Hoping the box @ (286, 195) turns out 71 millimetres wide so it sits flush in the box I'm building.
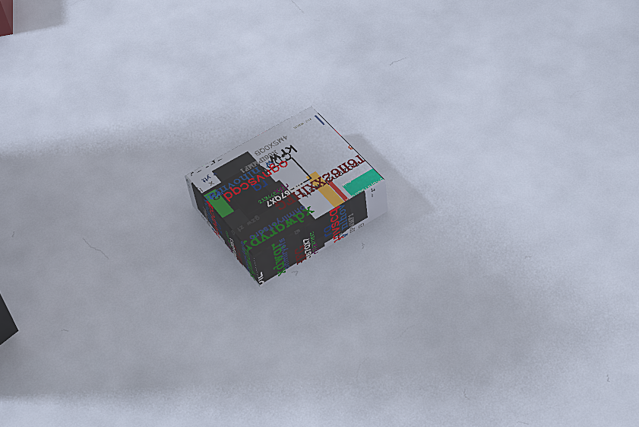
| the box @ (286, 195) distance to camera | 667 millimetres. |
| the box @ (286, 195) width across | 89 millimetres. |
